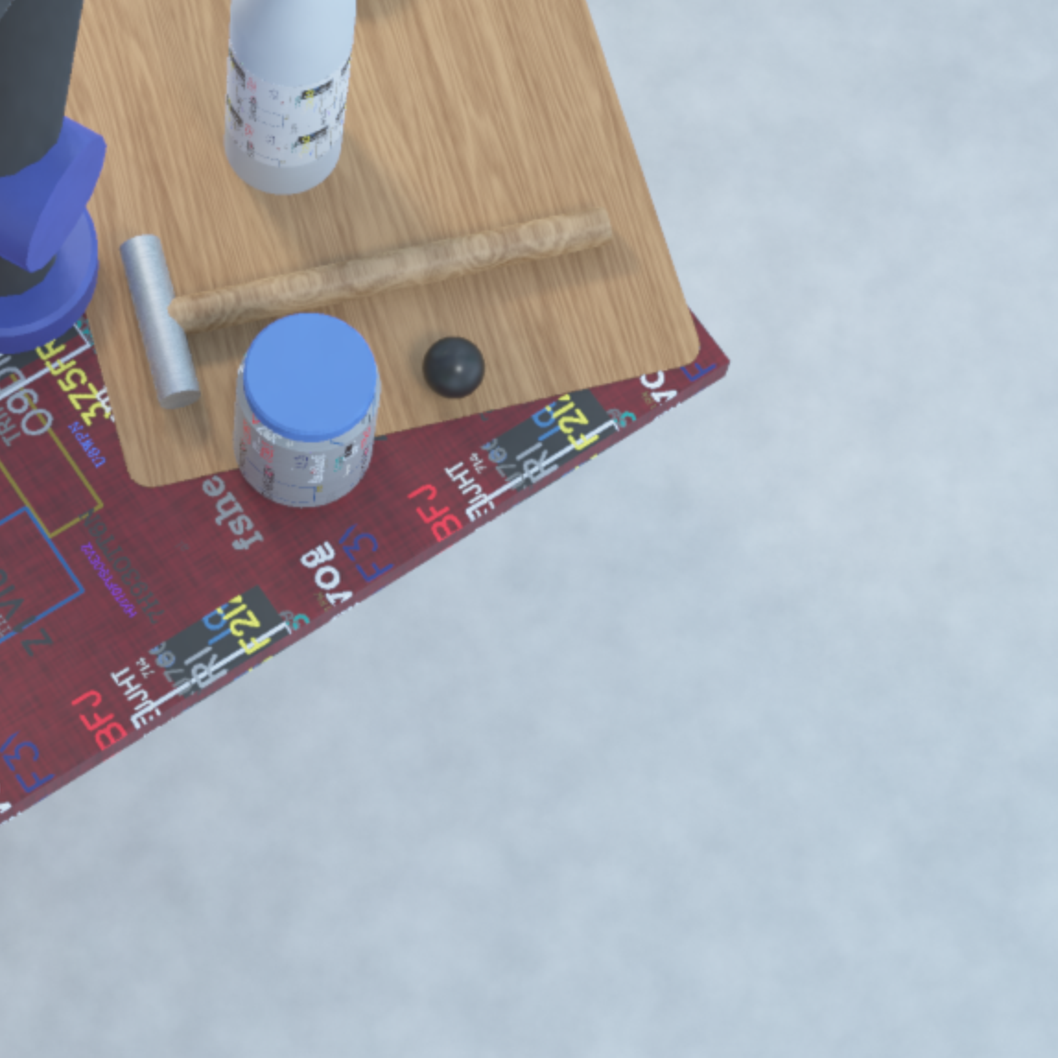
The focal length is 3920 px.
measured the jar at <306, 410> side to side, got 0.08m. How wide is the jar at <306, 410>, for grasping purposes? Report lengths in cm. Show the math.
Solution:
Actual size = 8.0 cm (your figure)
No estimate is needed, so the answer is 8.0 cm.
